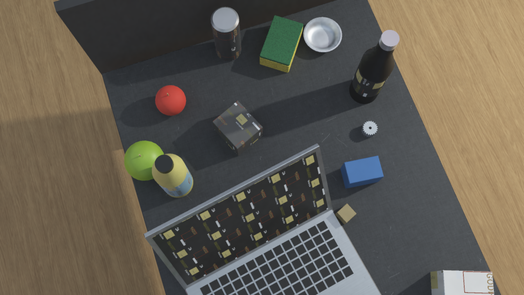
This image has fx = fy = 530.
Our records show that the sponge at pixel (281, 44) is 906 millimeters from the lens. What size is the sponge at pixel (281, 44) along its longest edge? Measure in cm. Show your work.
Depth ~ 90.6 cm (given)
Endpoints: (272, 67), (289, 19)
Span in the image = sqrt((289 - 272)**2 + (67 - 19)**2) = 51 px
Physical span = depth * span in the image / focal length = 90.6 * 51 / 530 = 8.7 cm
